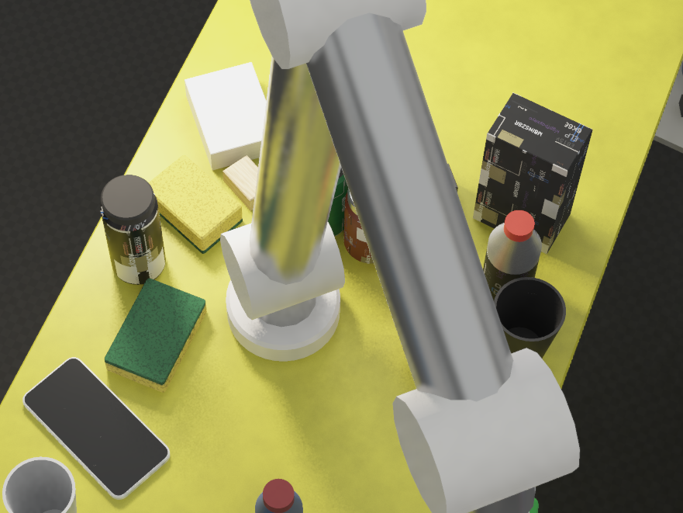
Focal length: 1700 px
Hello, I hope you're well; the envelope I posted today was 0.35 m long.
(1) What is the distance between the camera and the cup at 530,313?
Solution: 1.82 m
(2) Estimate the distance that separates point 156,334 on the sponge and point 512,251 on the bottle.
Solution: 0.38 m
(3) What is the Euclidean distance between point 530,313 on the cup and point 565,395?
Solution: 0.99 m
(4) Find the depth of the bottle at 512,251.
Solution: 1.75 m
